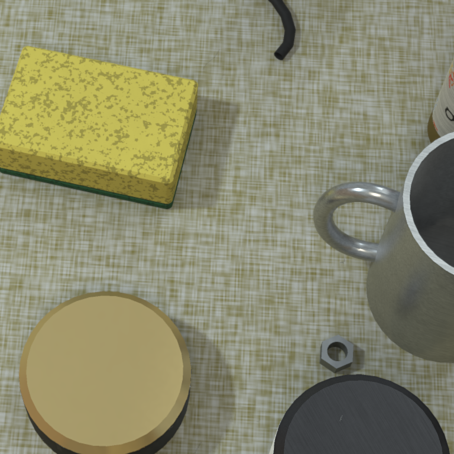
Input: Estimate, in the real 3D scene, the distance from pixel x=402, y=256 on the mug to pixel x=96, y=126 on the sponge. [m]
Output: 0.183 m
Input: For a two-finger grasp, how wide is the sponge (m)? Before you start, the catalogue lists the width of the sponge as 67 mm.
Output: 0.067 m
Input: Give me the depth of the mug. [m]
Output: 0.543 m
